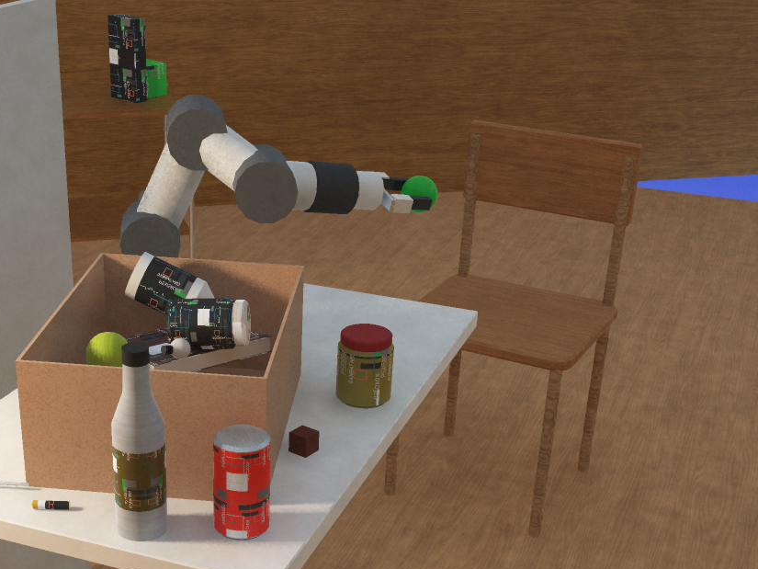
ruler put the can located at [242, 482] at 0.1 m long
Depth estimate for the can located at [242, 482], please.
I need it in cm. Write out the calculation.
Real size = 10.0 cm (from the question)
Edges: (242, 425), (242, 539)
Apparent size = 539 − 425 = 114 px
Focal length ≈ 1230 px
Distance from the camera = focal length × real size ÷ apparent size = 1230 × 10.0 ÷ 114 = 107.9 cm
